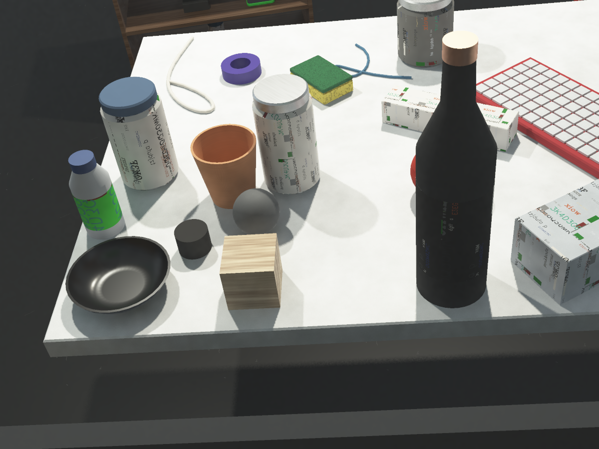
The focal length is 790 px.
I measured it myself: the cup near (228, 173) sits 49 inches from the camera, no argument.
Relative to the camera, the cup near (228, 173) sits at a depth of 49 inches.
